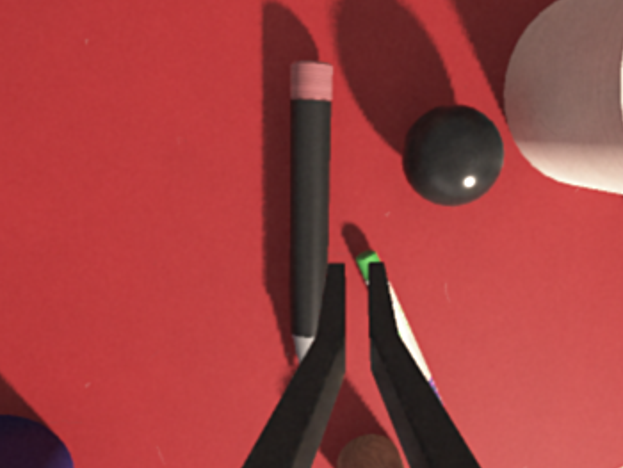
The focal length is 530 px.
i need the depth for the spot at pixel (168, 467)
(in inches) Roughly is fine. 10 inches
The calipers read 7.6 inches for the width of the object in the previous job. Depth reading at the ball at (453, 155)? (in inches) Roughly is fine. 7 inches
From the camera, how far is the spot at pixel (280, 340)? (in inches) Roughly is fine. 9 inches
